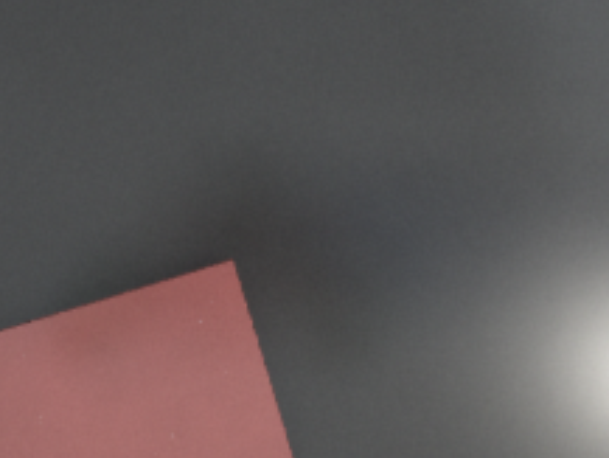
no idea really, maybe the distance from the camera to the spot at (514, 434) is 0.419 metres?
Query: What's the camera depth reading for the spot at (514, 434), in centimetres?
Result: about 20.3 centimeters
